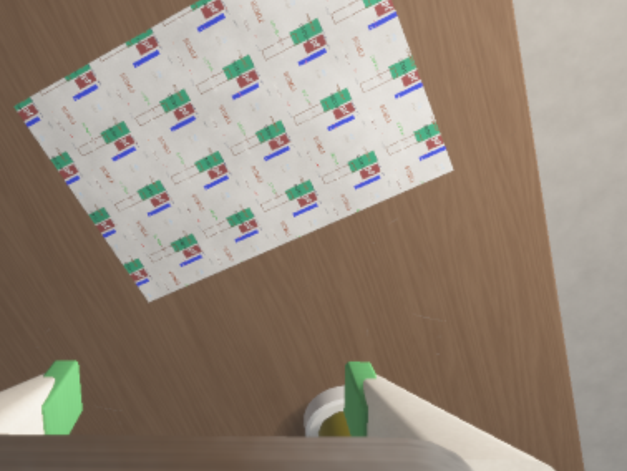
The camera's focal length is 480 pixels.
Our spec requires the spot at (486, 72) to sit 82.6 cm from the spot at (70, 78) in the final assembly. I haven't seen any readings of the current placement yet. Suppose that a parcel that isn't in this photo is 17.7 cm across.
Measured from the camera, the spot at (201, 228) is 41.5 cm away.
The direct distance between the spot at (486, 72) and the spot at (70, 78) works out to 32.2 cm.
